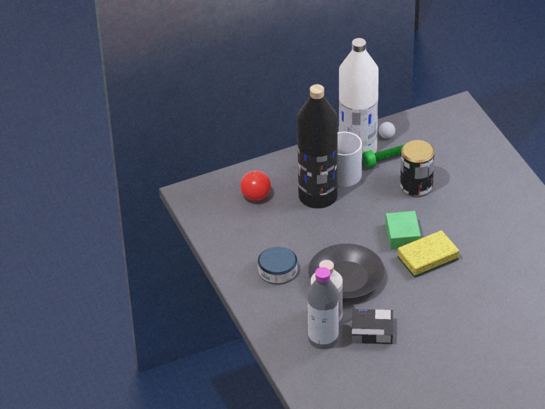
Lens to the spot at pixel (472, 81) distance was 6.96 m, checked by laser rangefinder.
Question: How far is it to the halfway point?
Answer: It works out to 3.48 m.

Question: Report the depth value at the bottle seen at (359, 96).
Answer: 4.86 m from the camera.

